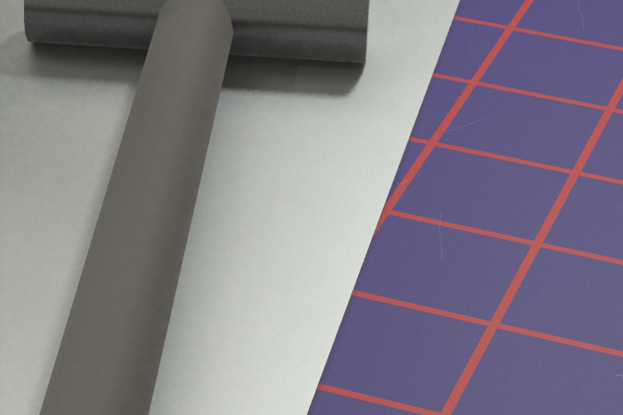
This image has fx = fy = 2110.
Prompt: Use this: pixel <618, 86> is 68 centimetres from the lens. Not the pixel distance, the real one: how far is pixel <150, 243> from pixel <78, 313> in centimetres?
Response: around 3.5 centimetres

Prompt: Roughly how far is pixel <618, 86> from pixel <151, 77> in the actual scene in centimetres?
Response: around 15.8 centimetres

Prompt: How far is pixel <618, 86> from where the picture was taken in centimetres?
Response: 68 centimetres

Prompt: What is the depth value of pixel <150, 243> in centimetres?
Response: around 53.6 centimetres

